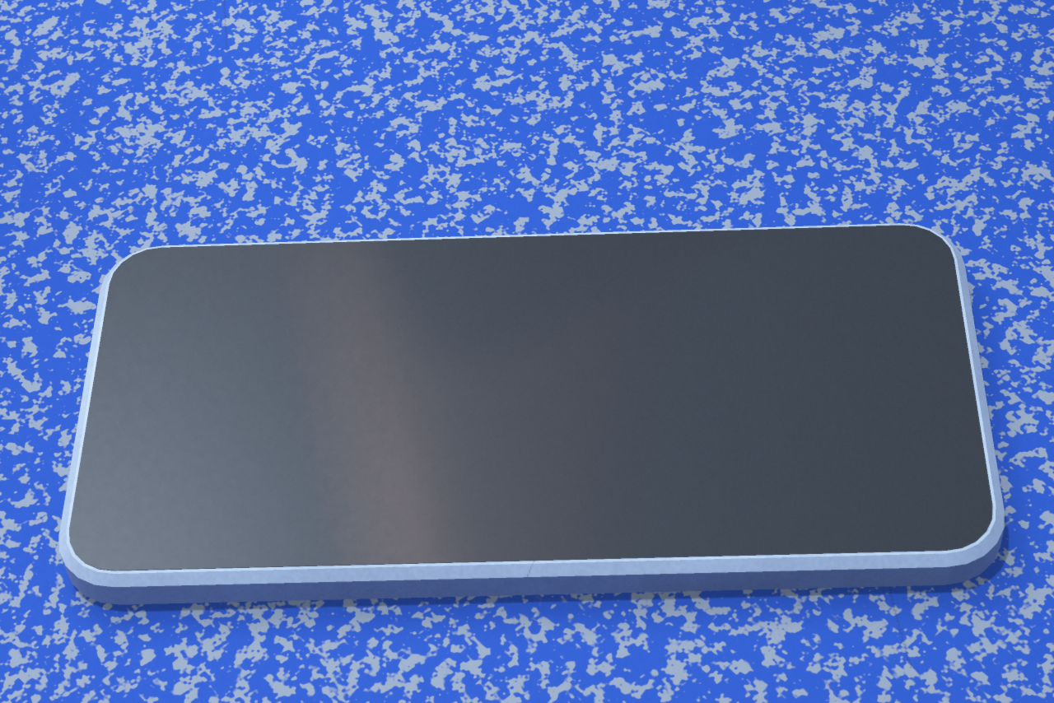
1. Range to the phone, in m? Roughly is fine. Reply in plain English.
I'd estimate 0.37 metres.
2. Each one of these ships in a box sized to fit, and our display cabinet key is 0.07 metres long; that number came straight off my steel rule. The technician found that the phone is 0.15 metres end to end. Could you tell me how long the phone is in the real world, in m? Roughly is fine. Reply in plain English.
It's 0.15 metres long.
